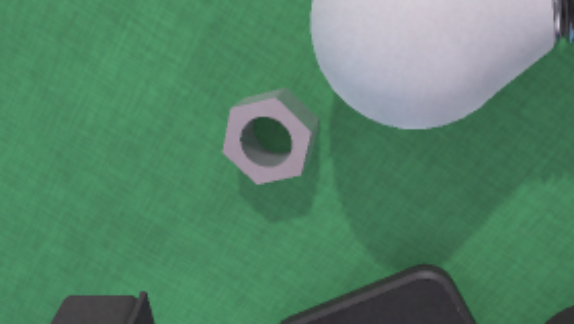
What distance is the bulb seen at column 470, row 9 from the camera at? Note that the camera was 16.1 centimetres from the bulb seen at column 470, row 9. 16.1 centimetres.
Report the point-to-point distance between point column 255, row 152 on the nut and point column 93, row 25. 8.8 centimetres.
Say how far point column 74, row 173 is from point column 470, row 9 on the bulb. 20.5 centimetres.
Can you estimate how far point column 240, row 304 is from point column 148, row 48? 12.9 centimetres.
